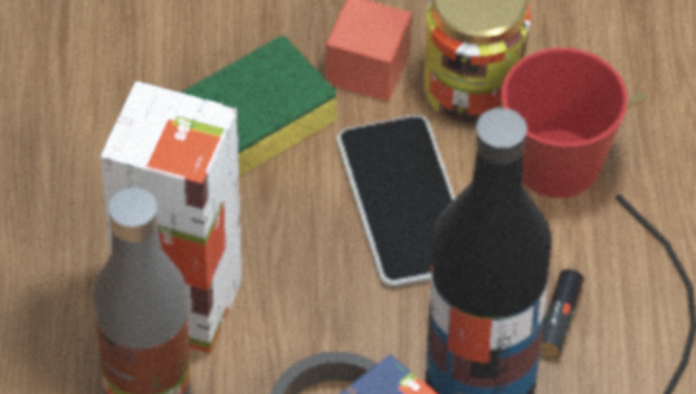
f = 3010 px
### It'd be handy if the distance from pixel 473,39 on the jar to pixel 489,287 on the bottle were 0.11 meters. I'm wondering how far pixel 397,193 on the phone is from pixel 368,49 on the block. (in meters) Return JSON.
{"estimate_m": 0.11}

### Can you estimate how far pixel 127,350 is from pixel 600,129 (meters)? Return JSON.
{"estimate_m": 0.42}

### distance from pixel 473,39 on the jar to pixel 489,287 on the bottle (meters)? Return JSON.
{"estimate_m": 0.28}

